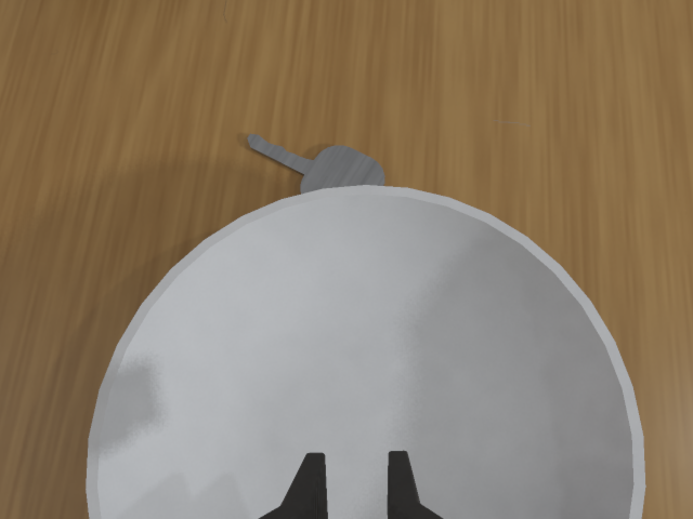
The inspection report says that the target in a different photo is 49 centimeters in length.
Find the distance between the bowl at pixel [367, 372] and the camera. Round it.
21 centimeters

